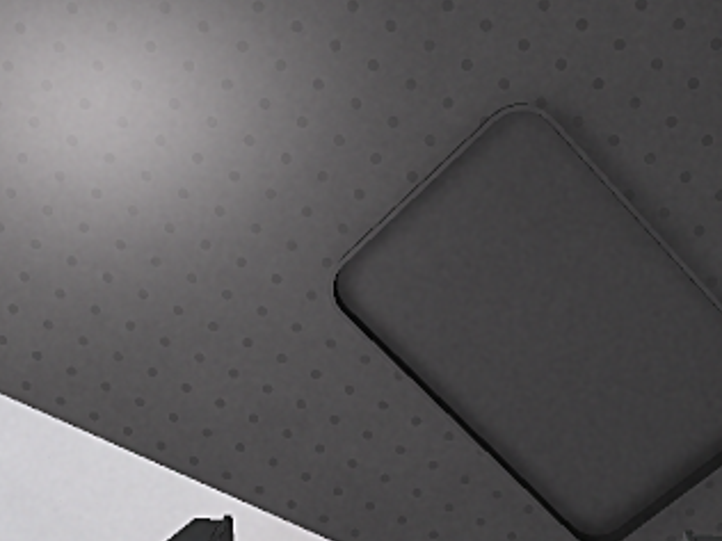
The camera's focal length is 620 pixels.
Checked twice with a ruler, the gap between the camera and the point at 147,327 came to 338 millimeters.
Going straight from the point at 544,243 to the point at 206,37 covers 182 millimeters.
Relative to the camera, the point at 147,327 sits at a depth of 338 millimeters.
